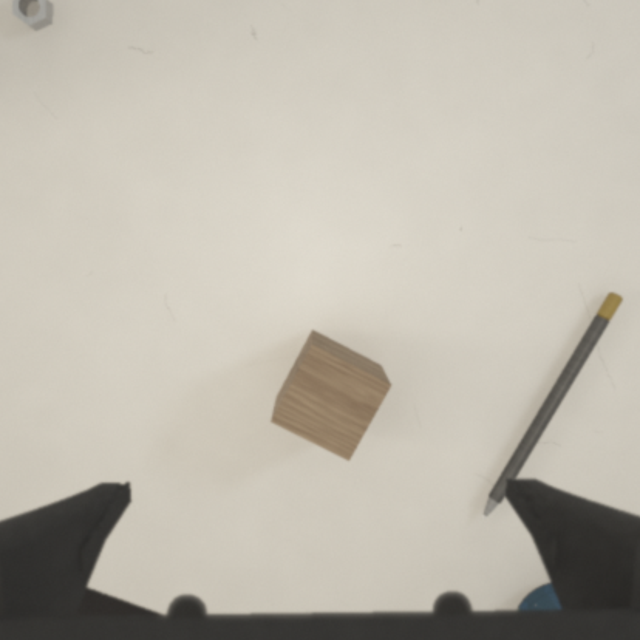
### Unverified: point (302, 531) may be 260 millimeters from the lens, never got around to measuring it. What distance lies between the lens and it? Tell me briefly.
The distance between the lens and point (302, 531) is 339 millimeters.

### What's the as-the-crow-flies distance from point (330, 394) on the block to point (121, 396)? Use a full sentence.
The direct distance between point (330, 394) on the block and point (121, 396) works out to 124 millimeters.

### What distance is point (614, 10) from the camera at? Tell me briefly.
Point (614, 10) has a depth from the camera of 298 millimeters.

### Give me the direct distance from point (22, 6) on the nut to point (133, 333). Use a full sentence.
Taking depth into account, point (22, 6) on the nut and point (133, 333) are 172 millimeters apart.

